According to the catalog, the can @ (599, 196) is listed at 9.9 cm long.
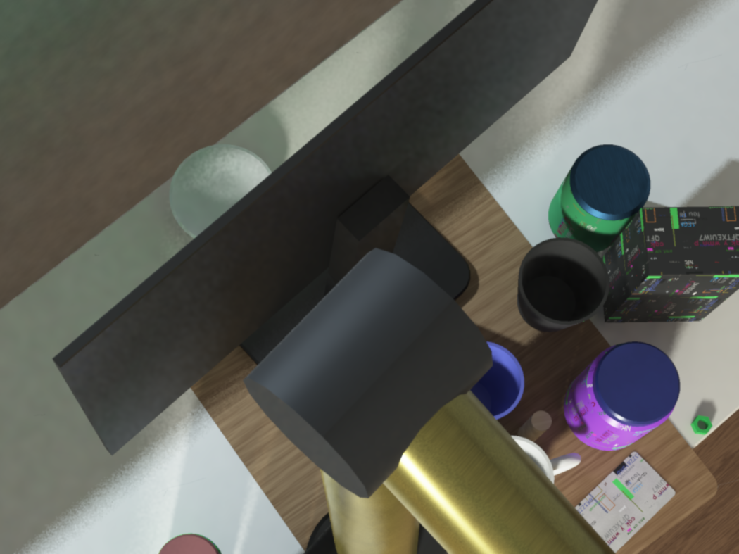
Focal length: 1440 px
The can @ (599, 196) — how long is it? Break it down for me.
Physical span = 9.9 cm (from the question)
So the length is 9.9 cm.
